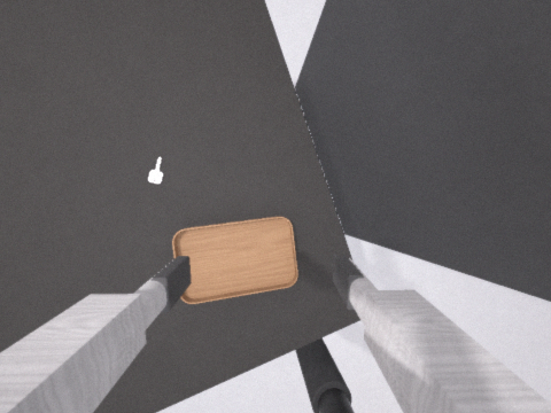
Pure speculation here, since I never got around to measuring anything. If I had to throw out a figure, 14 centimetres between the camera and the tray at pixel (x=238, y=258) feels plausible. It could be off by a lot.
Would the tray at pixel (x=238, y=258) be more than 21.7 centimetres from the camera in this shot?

Yep.

